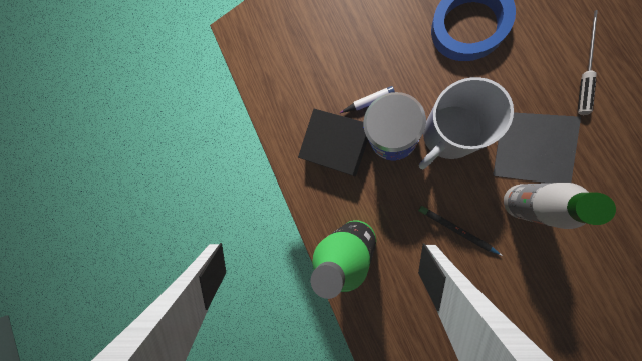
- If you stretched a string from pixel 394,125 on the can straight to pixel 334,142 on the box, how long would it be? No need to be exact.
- 12 cm.
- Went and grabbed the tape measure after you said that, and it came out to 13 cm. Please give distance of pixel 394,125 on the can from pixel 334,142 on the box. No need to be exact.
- 13 cm.
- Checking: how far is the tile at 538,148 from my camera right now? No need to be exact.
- 42 cm.
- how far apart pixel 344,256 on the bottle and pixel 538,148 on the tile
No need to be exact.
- 36 cm.
